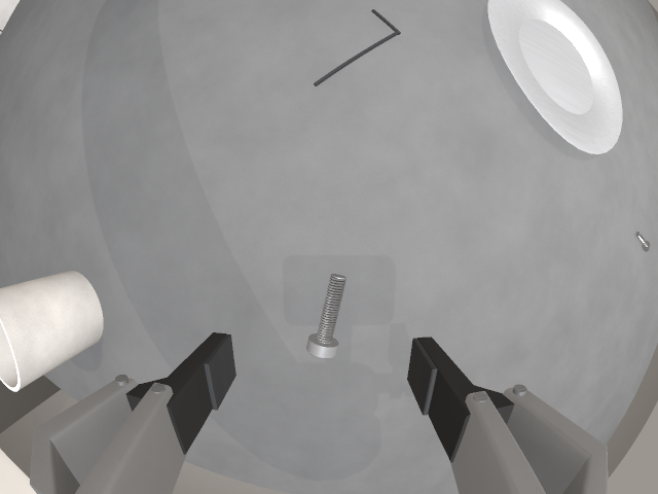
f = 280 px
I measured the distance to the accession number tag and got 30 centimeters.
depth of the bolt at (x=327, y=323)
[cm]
About 16.3 cm
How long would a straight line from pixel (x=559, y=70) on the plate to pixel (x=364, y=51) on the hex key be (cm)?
About 18.3 cm
